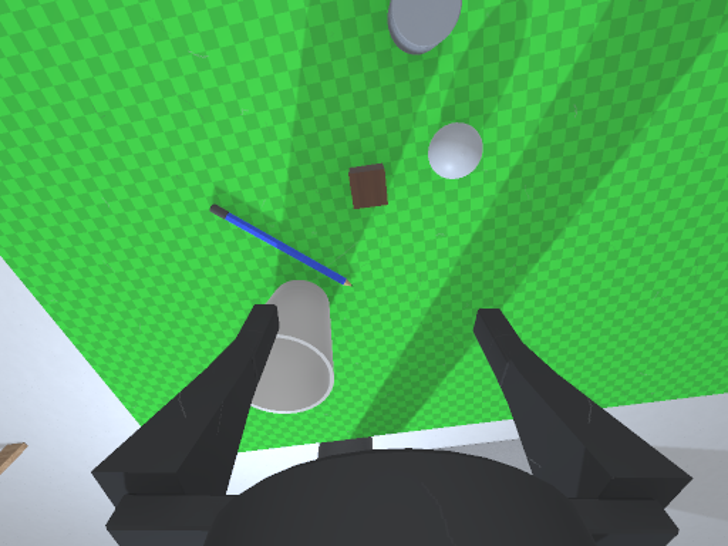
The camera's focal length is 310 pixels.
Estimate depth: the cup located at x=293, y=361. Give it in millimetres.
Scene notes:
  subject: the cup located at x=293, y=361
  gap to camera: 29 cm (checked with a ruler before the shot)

290 mm.

